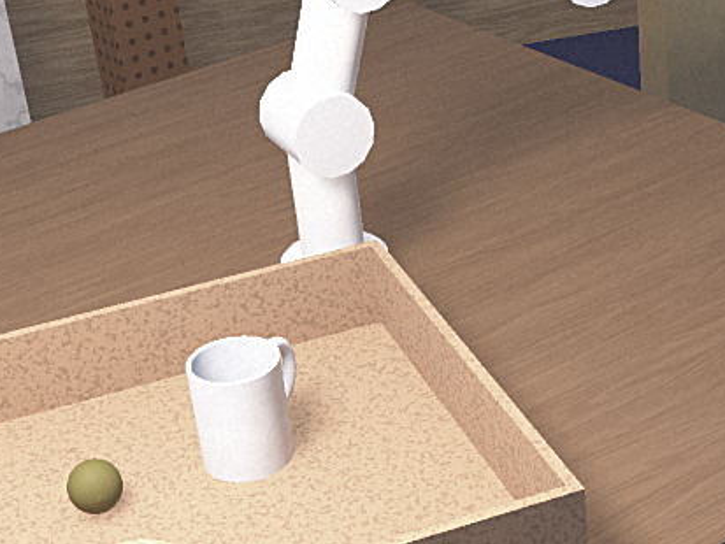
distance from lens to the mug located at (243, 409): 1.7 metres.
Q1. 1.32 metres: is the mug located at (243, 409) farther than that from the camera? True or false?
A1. true

